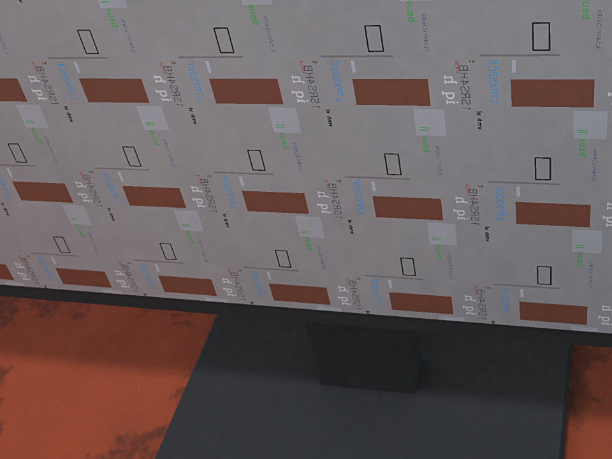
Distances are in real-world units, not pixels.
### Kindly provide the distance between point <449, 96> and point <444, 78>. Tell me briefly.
About 0.9 cm apart.

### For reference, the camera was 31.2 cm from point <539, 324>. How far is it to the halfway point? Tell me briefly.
That comes to 15.6 cm.

